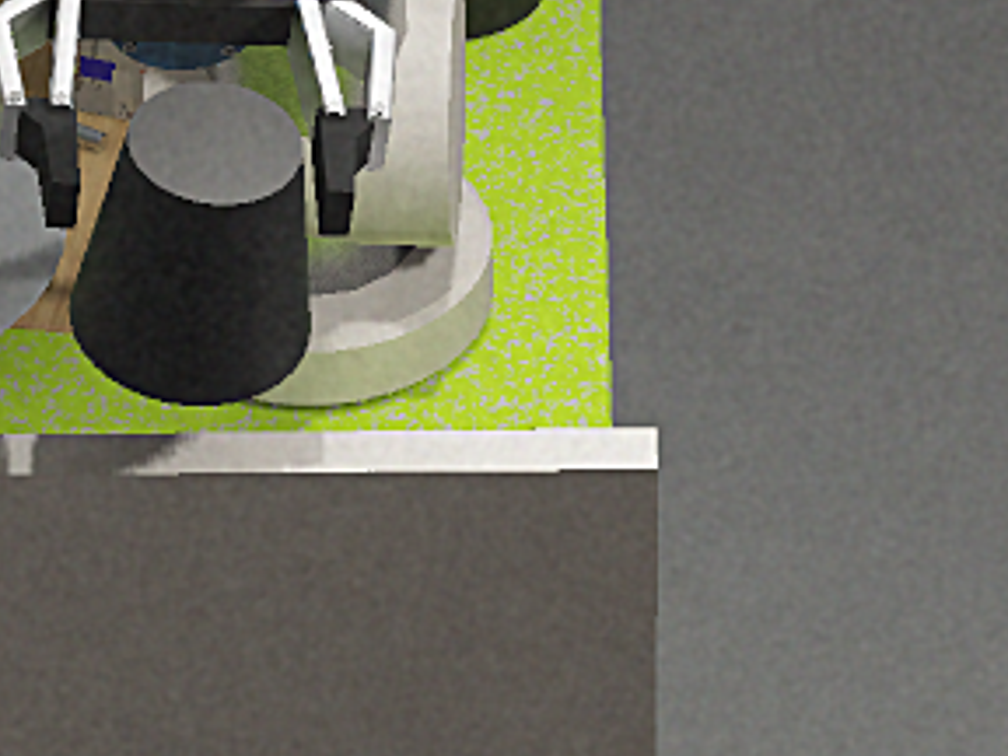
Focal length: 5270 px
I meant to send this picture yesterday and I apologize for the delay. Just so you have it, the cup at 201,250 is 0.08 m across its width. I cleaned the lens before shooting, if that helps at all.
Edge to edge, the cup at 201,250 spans 0.08 m.
